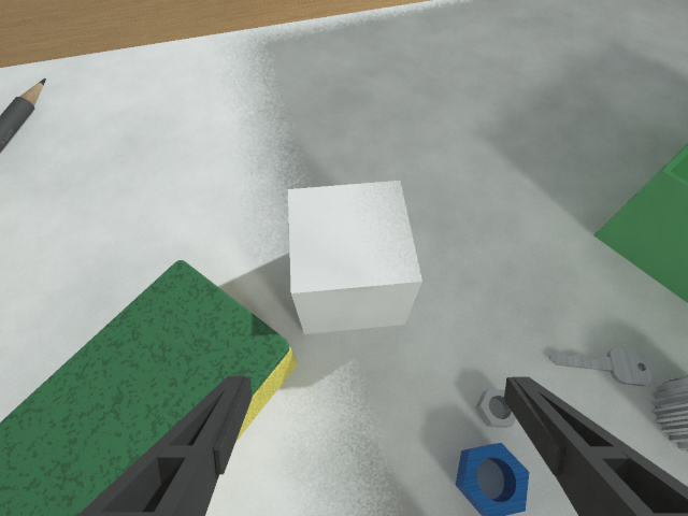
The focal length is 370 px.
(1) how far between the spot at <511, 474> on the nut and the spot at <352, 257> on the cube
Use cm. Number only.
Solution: 11.7
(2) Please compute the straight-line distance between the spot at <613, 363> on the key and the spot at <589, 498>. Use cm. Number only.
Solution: 15.3
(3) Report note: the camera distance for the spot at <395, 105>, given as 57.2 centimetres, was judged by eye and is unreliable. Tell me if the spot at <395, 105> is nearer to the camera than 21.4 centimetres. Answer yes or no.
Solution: No.
